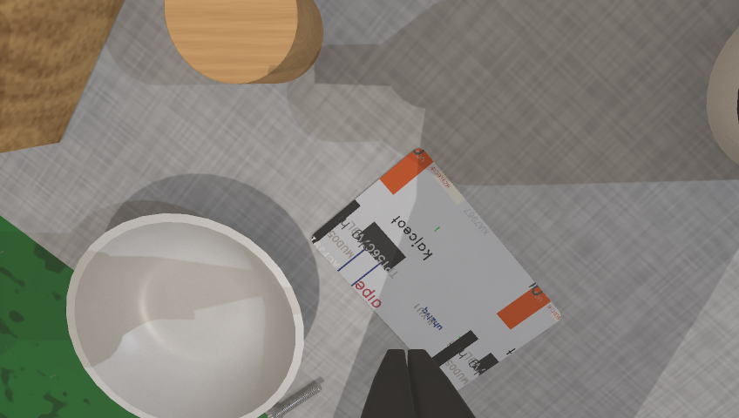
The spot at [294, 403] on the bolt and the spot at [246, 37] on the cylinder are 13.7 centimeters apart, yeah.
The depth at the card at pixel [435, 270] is 17.3 centimeters.
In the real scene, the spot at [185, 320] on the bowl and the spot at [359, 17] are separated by 12.6 centimeters, point to point.
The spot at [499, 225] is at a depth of 16.8 centimeters.
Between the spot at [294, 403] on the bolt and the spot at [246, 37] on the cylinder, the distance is 13.7 centimeters.
